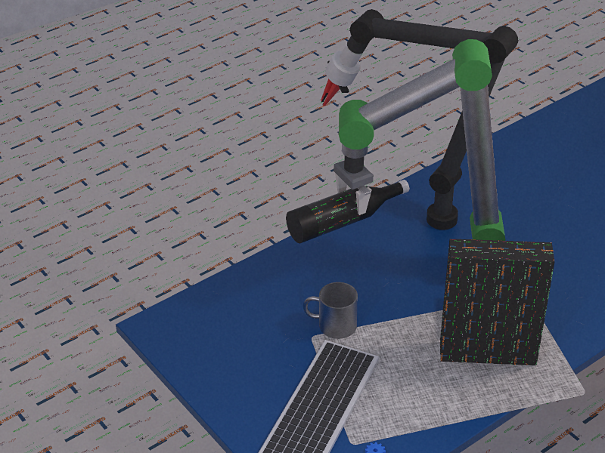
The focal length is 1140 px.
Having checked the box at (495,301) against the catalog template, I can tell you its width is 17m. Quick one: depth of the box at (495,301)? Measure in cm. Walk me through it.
17m can't be right, so I'll go by the picture.
Real size: about 21.4 cm
Edges: (444, 298), (546, 304)
Size in the image = sqrt((546 - 444)^2 + (304 - 298)^2) = 102 px
Depth = focal length * real size / size in the image = 1140 * 21.4 / 102 = 239.2 cm
